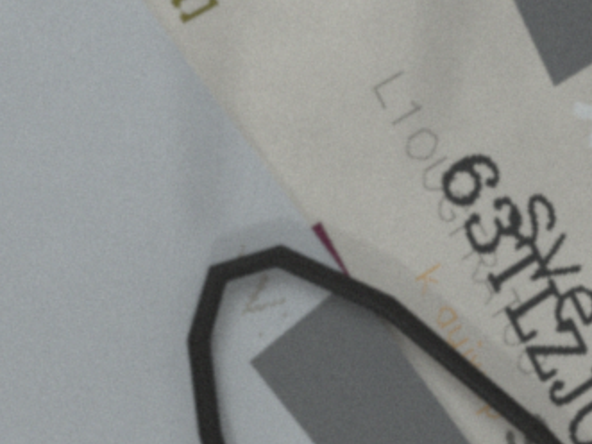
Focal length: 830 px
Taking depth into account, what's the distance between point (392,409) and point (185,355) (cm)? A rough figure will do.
4 centimeters
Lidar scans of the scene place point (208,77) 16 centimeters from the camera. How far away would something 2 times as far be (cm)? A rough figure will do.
32 centimeters
